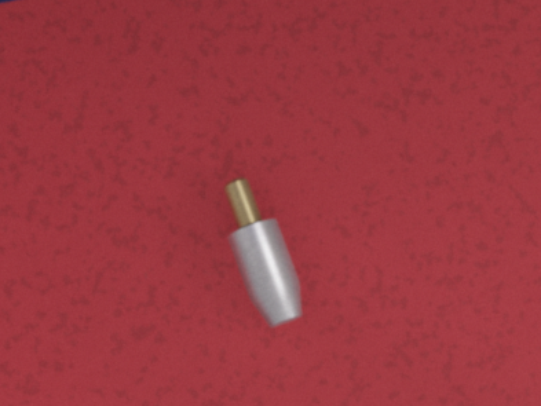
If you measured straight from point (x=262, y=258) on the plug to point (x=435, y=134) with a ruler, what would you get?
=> Roughly 4.9 cm.
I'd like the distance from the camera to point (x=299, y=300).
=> Roughly 34.9 cm.
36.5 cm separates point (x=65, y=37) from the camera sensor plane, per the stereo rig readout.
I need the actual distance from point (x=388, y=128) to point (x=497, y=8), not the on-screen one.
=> Roughly 3.6 cm.
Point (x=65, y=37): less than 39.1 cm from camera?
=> Yep.
